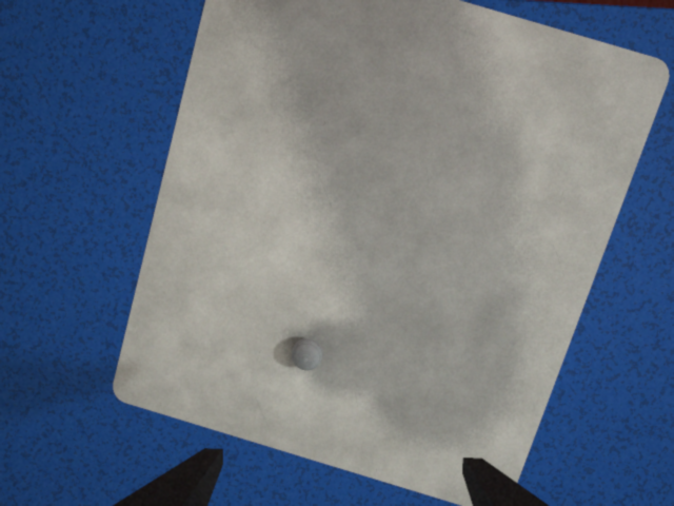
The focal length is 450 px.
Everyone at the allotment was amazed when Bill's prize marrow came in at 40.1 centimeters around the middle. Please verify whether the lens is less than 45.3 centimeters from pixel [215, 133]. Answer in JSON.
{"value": true}
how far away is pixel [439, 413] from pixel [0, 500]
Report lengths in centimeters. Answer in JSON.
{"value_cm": 41}
